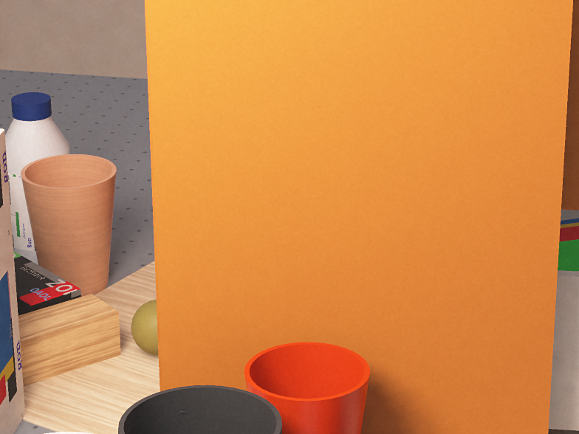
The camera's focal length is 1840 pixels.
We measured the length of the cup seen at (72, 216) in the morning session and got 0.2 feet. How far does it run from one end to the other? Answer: 0.2 feet
